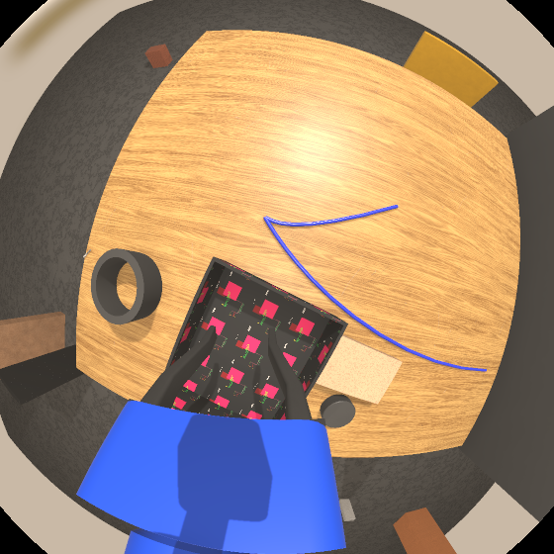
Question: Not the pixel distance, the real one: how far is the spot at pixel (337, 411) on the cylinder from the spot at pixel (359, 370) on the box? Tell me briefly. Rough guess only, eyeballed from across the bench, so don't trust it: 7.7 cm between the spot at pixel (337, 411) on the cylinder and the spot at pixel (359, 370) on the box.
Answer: Around 6.6 cm.

